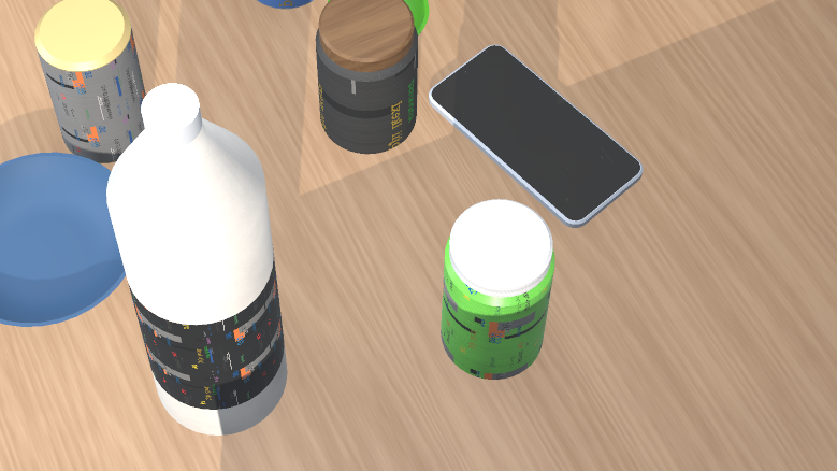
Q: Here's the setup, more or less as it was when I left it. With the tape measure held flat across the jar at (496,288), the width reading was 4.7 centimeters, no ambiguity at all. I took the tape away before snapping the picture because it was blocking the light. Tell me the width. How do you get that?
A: Real span ~ 4.7 cm (as stated)
So the width is 4.7 cm.
